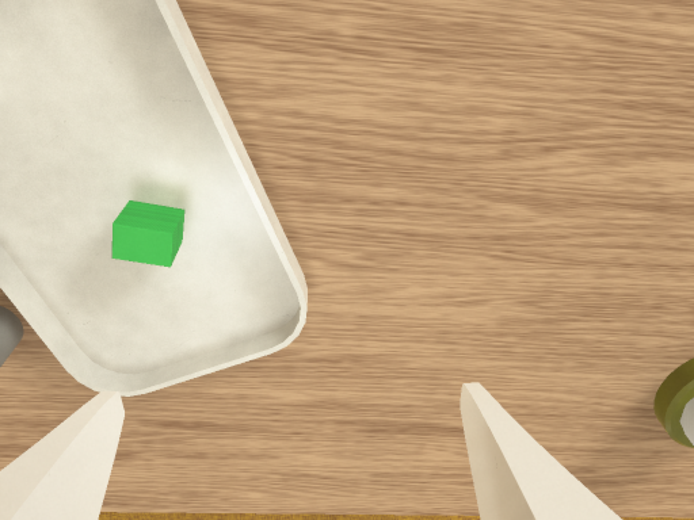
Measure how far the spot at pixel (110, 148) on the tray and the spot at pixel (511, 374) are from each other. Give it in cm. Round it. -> 33
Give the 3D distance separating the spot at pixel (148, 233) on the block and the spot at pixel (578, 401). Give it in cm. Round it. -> 35
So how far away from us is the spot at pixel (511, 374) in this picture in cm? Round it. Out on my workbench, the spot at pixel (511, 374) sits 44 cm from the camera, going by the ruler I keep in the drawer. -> 44
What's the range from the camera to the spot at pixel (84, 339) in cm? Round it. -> 40
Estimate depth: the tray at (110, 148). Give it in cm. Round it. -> 34
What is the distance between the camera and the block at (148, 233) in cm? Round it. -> 33
